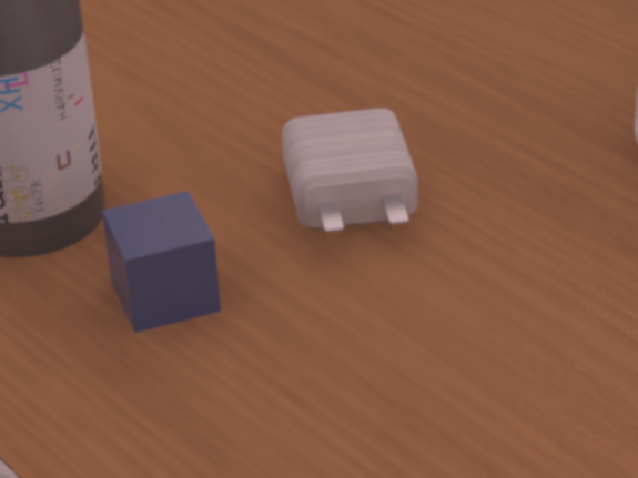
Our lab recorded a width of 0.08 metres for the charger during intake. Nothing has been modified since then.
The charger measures 0.08 metres across.
